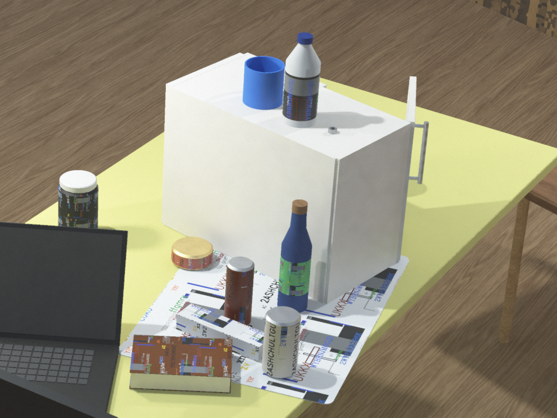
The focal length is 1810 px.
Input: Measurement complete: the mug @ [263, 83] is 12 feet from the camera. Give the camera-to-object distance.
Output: 12 feet
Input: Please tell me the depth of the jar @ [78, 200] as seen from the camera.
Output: around 12.3 feet
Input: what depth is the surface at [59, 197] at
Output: around 12.4 feet
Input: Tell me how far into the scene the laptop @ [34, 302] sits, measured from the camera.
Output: around 11.4 feet
